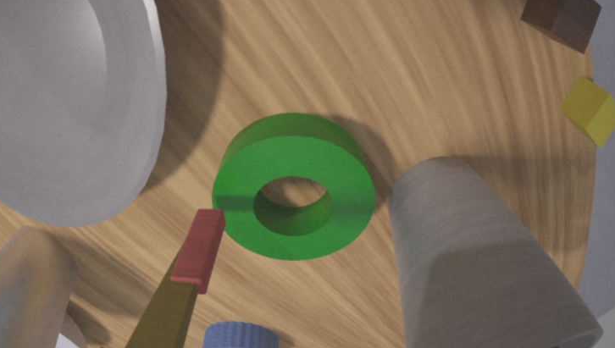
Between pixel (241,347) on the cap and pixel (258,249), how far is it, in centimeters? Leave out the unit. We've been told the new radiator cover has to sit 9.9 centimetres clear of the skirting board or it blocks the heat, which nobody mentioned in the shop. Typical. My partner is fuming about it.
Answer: 10.8
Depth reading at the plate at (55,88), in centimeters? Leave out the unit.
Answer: 10.6
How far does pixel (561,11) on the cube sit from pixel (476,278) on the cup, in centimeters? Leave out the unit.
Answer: 9.5
